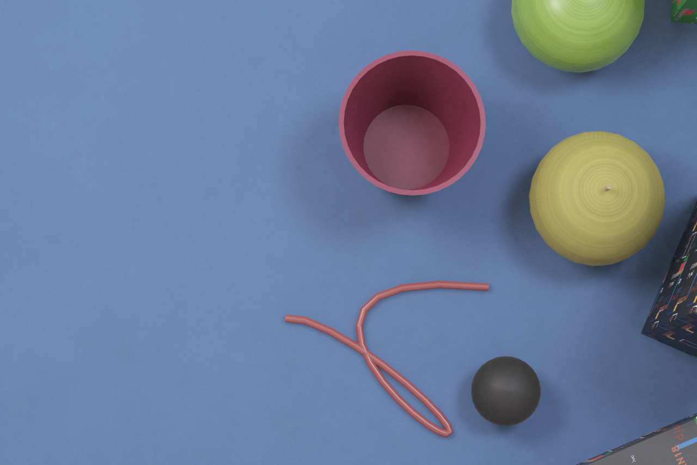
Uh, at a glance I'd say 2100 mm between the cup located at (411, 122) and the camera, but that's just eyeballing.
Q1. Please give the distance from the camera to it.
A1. Approx. 1152 mm

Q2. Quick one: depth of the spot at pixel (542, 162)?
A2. Approx. 1105 mm

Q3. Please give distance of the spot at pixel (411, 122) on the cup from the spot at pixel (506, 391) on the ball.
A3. Approx. 184 mm

